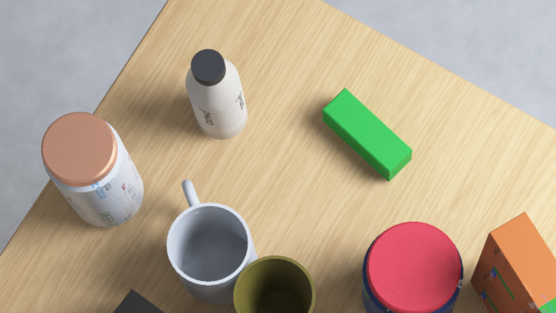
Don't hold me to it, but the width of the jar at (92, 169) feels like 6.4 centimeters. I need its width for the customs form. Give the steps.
Depth ≈ 121.8 cm
Edge pixels: (62, 192), (124, 146)
Apparent size = √((124 - 62)² + (192 - 146)²) = 77 px
Focal length ≈ 1400 px
Real size = depth × apparent size / focal length = 121.8 × 77 / 1400 = 6.7 cm
